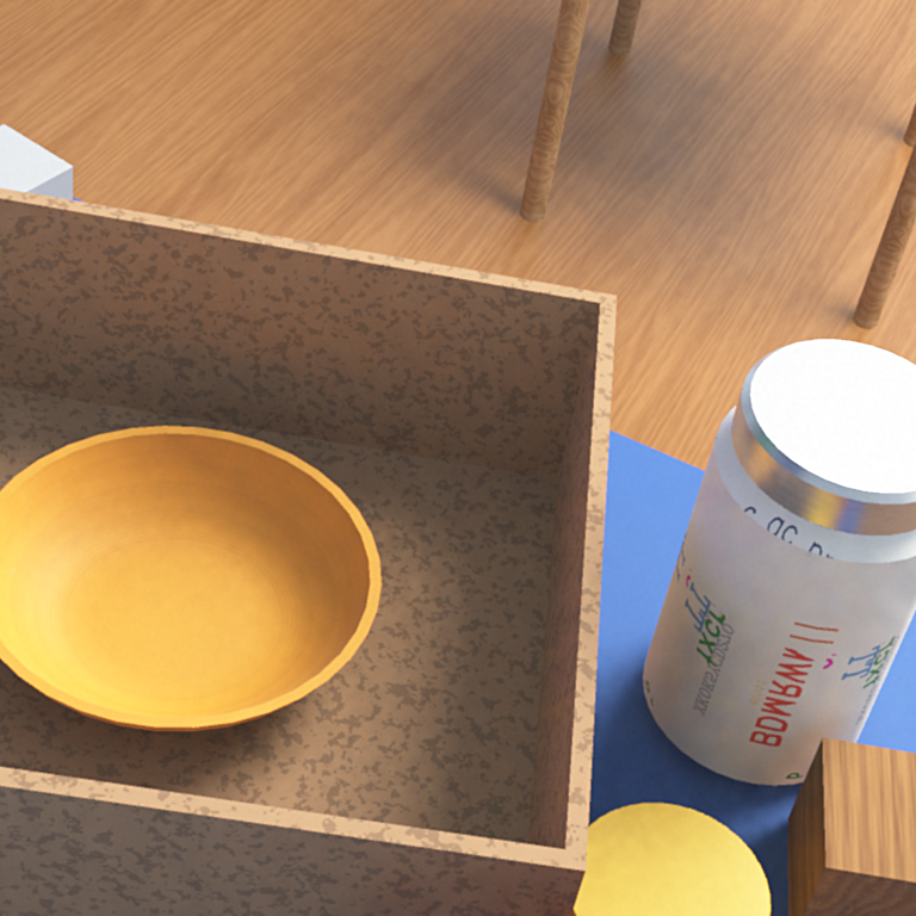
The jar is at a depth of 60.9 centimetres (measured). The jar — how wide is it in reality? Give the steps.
Distance from the camera ~ 60.9 cm (your figure)
Edges: (691, 513), (914, 611)
Apparent size = sqrt((914 - 691)**2 + (611 - 513)**2) = 244 px
Focal length ~ 1960 px
Actual size = distance from the camera * apparent size / focal length = 60.9 * 244 / 1960 = 7.6 cm
